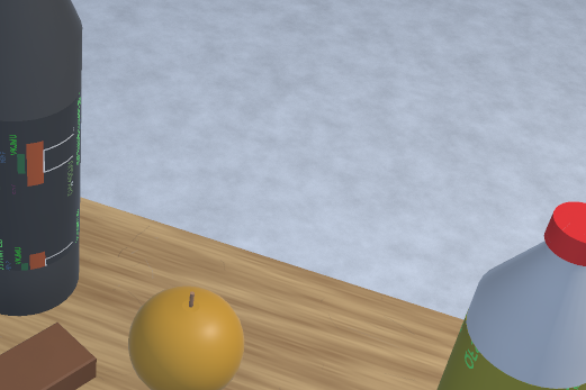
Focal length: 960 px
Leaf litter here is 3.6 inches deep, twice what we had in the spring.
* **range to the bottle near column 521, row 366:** 18 inches
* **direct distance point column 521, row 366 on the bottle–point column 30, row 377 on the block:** 10 inches
